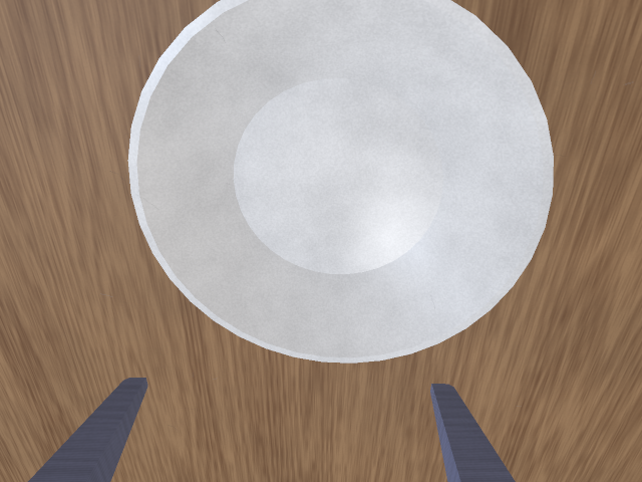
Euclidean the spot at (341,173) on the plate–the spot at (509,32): 7 centimeters.
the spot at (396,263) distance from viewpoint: 18.5 centimeters.
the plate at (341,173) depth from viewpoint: 16.9 centimeters.
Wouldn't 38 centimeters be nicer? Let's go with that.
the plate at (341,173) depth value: 16.9 centimeters.
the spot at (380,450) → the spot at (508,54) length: 20.9 centimeters.
